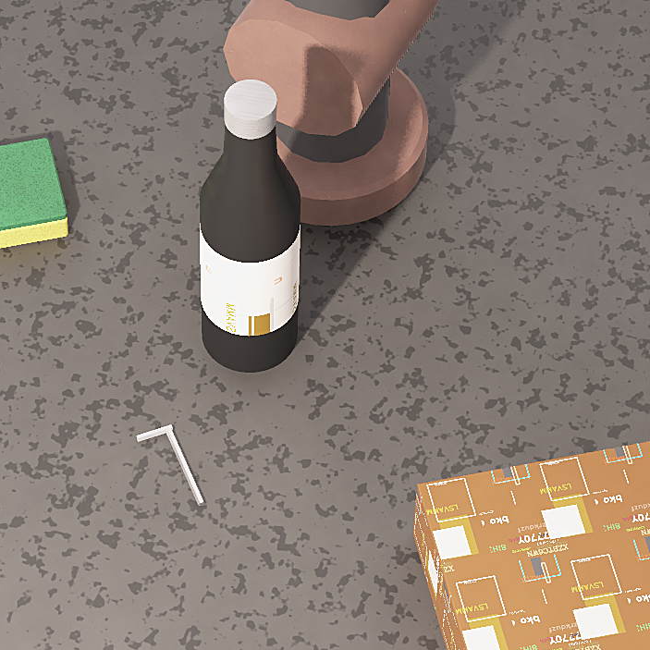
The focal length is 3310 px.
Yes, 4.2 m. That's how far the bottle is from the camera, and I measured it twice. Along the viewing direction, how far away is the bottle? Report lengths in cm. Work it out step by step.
Distance = 420.0 cm (as stated)
There's nothing to calculate: the depth is 420.0 cm.
